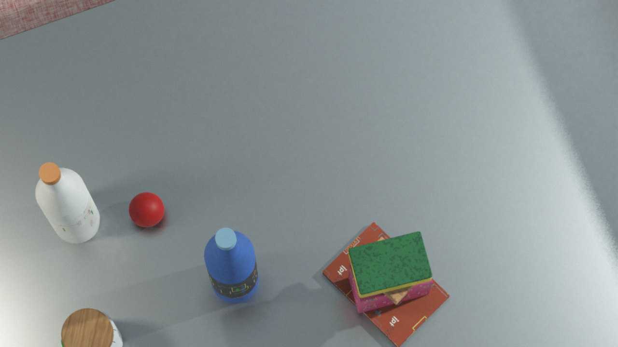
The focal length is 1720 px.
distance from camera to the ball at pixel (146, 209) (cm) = 273
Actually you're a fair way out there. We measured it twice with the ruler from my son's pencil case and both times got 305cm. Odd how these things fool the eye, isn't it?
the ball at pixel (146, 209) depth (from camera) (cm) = 305
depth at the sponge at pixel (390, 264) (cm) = 289
